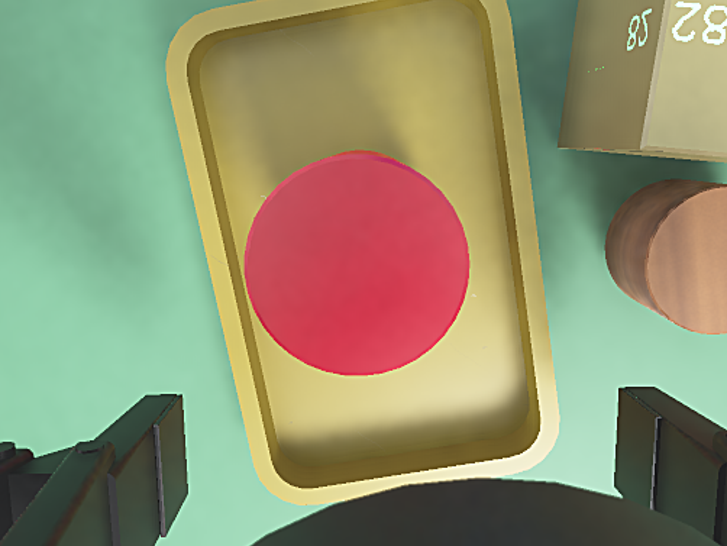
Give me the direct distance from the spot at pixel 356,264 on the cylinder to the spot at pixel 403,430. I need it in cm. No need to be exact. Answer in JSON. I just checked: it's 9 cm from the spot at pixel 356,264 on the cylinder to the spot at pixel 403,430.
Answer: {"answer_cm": 9}
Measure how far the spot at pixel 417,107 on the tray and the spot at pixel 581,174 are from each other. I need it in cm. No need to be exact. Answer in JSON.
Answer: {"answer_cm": 5}
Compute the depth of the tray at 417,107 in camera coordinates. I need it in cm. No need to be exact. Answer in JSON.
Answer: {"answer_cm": 17}
